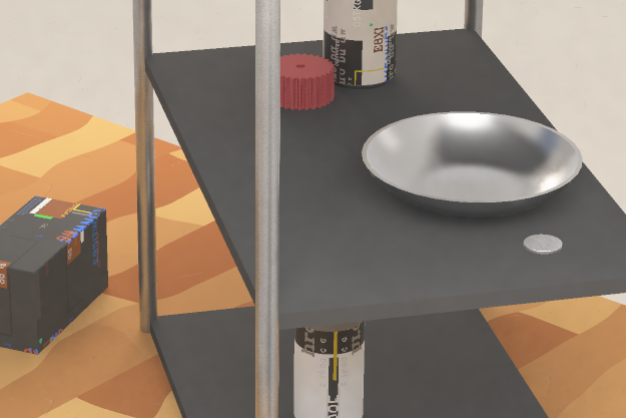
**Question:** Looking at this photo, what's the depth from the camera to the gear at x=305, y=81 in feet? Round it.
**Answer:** ~6 feet

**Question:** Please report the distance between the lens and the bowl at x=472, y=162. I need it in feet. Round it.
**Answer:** ~5 feet

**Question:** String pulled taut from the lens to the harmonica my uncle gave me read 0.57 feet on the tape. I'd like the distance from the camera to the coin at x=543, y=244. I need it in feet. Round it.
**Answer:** ~5 feet

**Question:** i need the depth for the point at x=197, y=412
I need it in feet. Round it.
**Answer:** ~6 feet

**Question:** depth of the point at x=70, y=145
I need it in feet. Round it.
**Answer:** ~7 feet

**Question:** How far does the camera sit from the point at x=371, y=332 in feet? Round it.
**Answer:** ~6 feet

